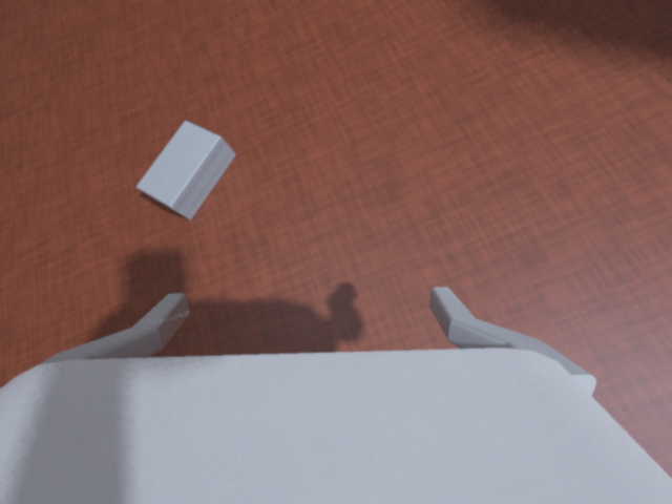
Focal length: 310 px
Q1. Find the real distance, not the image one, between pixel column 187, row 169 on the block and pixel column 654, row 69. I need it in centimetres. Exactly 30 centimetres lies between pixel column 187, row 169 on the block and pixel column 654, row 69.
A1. 30

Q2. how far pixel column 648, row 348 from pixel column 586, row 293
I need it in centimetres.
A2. 3

